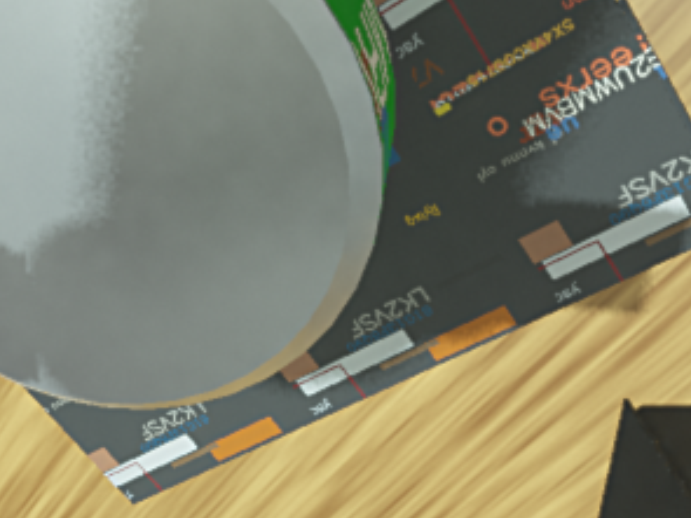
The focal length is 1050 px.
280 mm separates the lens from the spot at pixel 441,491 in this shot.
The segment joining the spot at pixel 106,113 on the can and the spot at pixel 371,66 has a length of 45 mm.
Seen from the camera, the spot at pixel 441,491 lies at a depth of 280 mm.
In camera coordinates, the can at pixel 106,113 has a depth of 174 mm.
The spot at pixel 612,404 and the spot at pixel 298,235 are 114 mm apart.
